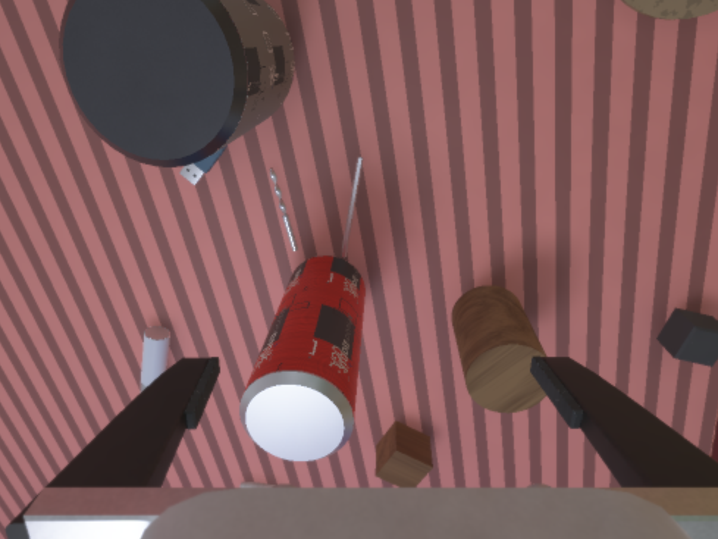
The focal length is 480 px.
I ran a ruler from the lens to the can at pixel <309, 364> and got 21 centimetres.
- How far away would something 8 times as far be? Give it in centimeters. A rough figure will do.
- 168 centimetres
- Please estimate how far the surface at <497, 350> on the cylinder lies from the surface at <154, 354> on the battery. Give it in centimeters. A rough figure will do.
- 24 centimetres
